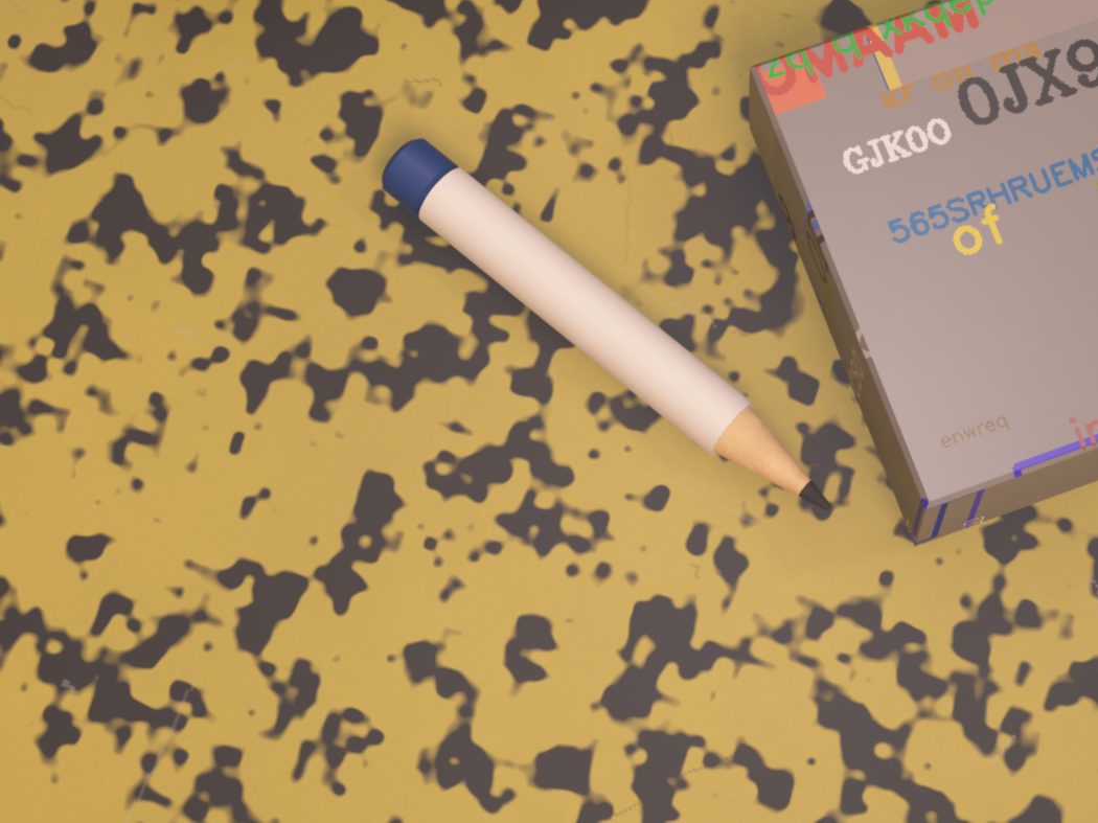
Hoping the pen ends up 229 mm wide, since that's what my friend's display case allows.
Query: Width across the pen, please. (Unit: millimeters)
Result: 10
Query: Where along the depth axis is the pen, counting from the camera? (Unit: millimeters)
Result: 394
